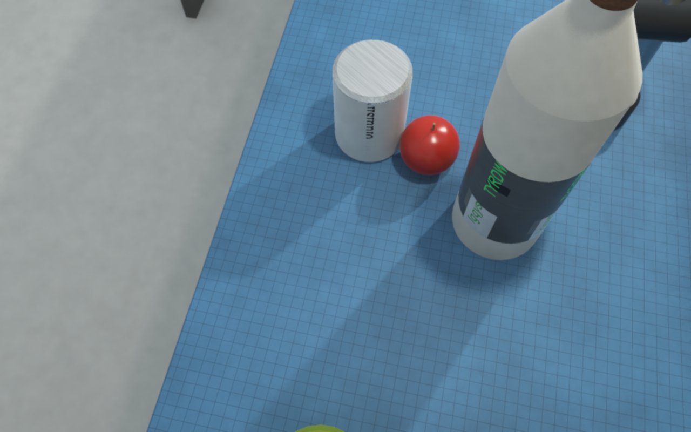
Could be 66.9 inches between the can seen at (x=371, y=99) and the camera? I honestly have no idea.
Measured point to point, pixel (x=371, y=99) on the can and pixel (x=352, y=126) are 1.9 inches apart.
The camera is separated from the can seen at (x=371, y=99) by 20.9 inches.
